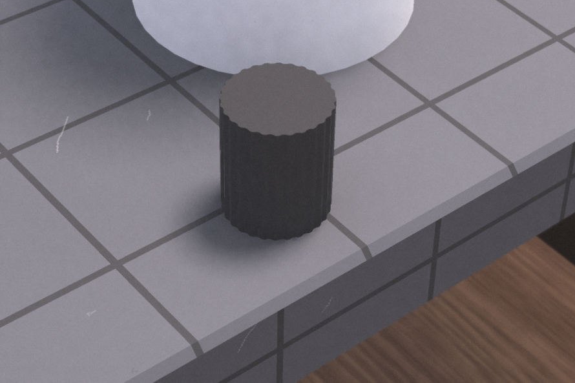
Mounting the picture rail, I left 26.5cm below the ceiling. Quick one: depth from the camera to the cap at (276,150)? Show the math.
Actual size ≈ 2.4 cm
Edge pixels: (219, 151), (333, 151)
Size in the image = 333 - 219 = 114 px
Focal length ≈ 1530 px
Depth = focal length · actual size / size in the image = 1530 · 2.4 / 114 = 32.2 cm
